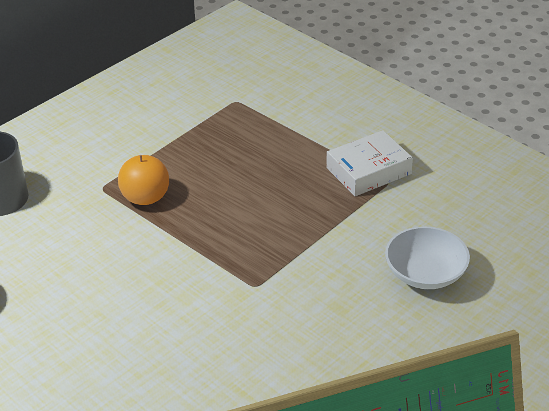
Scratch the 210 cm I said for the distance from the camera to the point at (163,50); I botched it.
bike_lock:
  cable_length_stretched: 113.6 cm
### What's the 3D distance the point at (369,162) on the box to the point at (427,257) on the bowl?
That's roughly 16.2 cm.

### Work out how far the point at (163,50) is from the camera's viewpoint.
Maybe 172 cm.

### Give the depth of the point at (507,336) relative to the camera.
That's 100.9 cm.

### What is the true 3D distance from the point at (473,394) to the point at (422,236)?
Somewhere around 37.8 cm.

